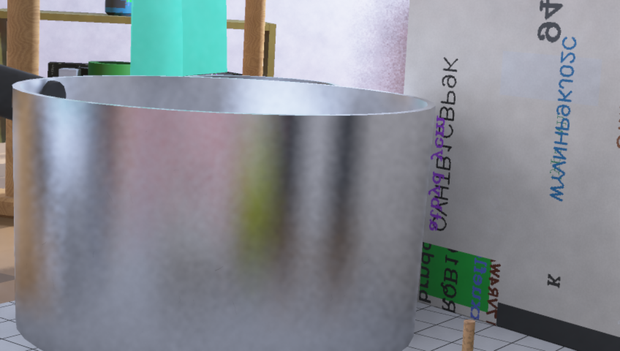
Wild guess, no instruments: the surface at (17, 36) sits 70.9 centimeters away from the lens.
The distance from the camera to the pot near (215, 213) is 39.3 centimeters.
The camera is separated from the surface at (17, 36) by 66.7 centimeters.
